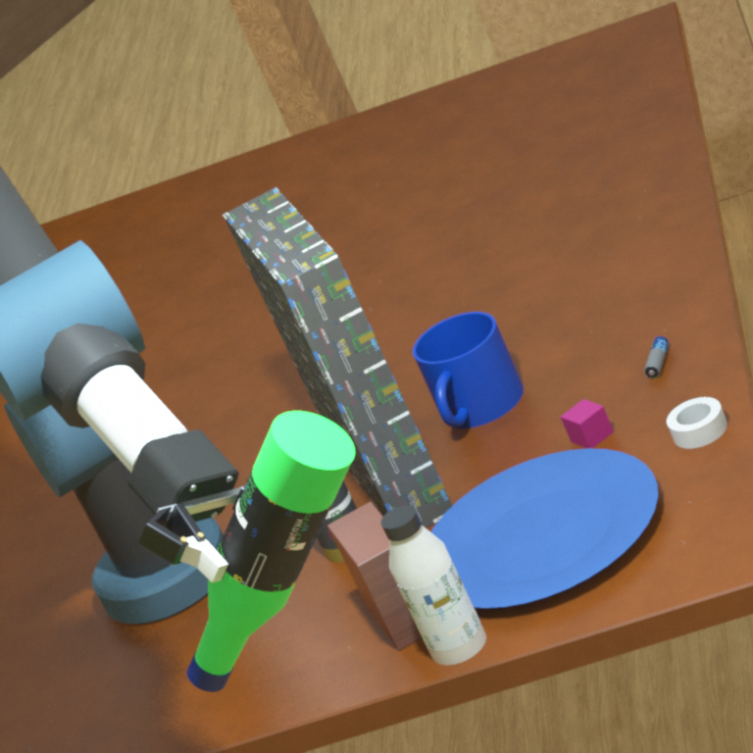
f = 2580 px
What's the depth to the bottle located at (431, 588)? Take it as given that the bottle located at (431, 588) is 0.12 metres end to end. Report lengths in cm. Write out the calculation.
True size = 12.0 cm (given)
Opposite edges: (394, 508), (465, 660)
Size in the image = sqrt((465 - 394)**2 + (660 - 508)**2) = 168 px
Depth = focal length * true size / size in the image = 2580 * 12.0 / 168 = 184.3 cm
